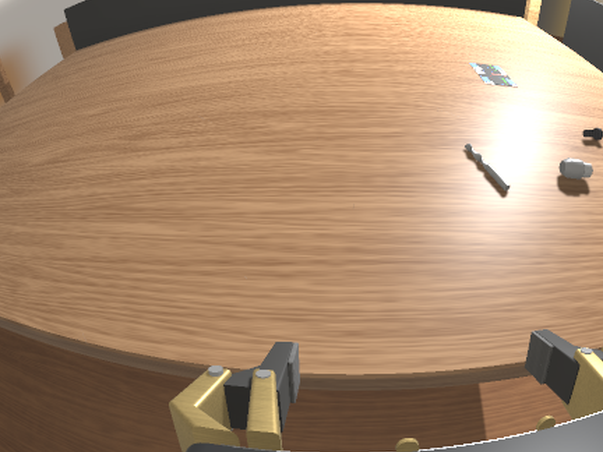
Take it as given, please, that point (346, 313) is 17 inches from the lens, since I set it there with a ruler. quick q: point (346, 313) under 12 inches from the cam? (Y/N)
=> N.
